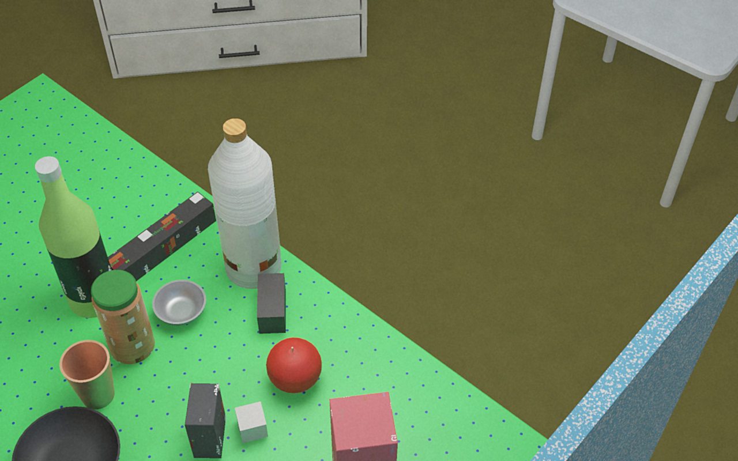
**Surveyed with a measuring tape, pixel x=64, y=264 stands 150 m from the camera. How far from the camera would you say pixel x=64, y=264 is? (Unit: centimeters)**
I think there's been a mix-up: it looks like 146 cm, not 150 m.

